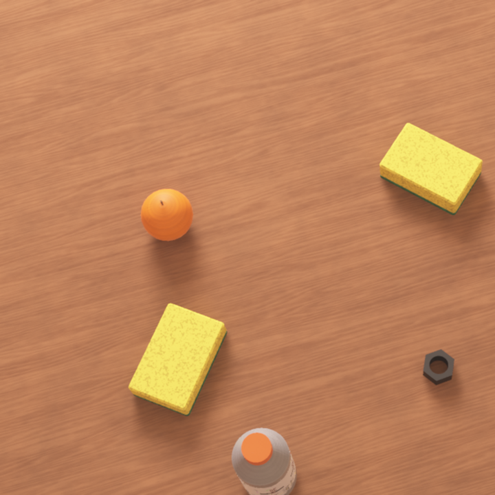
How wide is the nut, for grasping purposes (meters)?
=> 0.03
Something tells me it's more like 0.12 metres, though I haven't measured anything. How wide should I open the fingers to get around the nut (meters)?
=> 0.03
